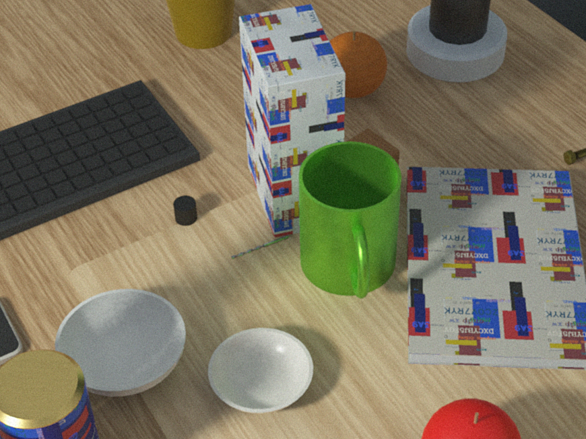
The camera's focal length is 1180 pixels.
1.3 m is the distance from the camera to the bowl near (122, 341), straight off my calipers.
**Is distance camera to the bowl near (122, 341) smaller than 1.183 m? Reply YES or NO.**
NO.

